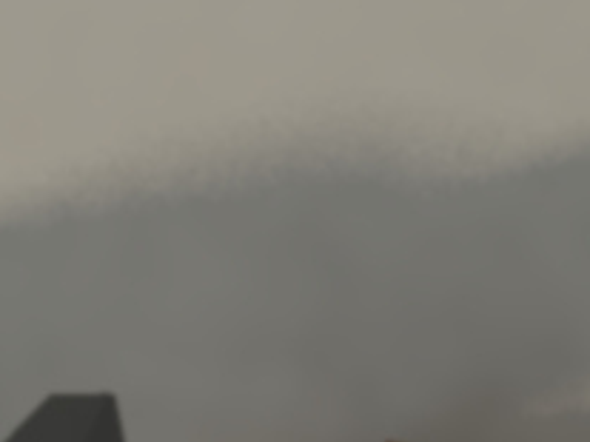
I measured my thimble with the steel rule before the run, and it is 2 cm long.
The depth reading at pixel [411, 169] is 12.3 cm.
